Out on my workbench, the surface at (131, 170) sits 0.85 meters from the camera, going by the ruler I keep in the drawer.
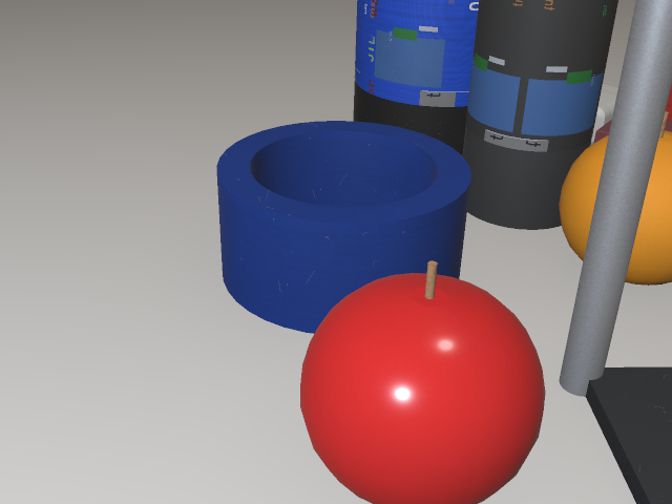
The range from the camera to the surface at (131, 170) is 0.85 meters.
